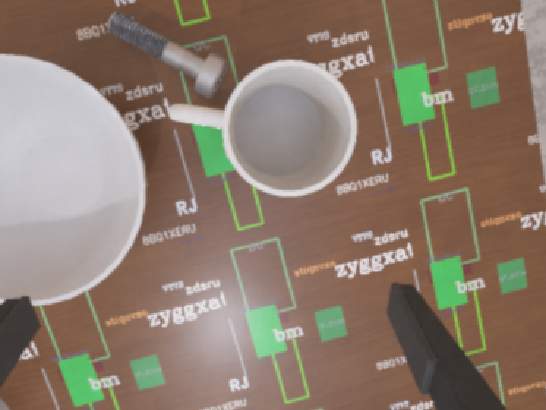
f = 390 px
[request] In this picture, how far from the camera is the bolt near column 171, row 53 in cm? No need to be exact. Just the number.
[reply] 26
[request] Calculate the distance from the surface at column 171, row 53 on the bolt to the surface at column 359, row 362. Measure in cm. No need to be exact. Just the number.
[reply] 29
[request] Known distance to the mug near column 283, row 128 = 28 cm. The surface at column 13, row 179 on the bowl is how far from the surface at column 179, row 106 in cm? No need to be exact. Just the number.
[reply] 15
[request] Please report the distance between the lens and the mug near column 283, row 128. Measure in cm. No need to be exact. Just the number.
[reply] 28
